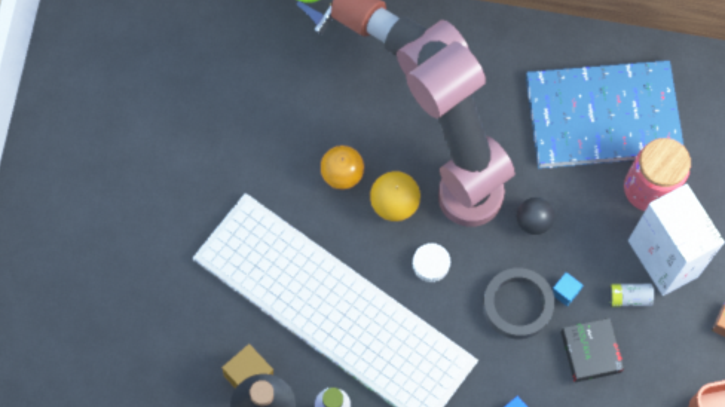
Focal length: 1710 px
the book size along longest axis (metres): 0.22
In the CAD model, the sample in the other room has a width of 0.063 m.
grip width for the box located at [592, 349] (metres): 0.07
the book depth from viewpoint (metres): 2.63
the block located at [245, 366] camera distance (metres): 2.49
